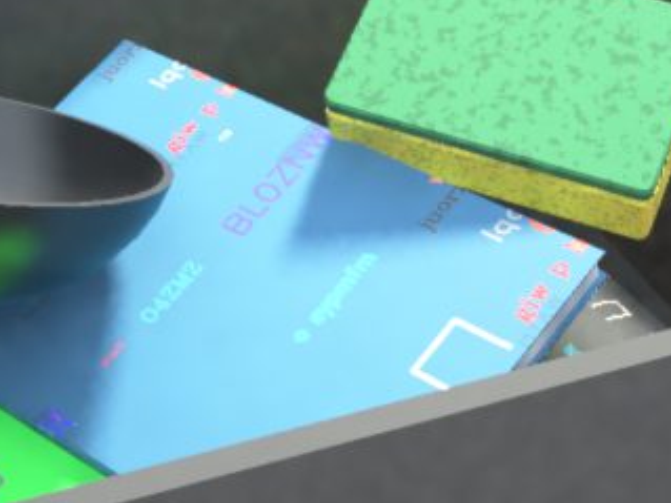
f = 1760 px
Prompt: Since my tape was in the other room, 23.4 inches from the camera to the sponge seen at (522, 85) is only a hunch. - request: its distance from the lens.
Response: 20.8 inches.

